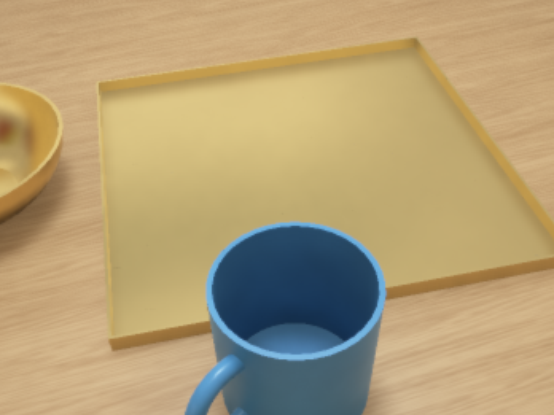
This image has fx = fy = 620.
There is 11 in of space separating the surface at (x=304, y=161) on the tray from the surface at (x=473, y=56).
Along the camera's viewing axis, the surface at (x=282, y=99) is 27.2 in out.
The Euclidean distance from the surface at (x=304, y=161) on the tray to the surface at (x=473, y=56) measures 11 in.
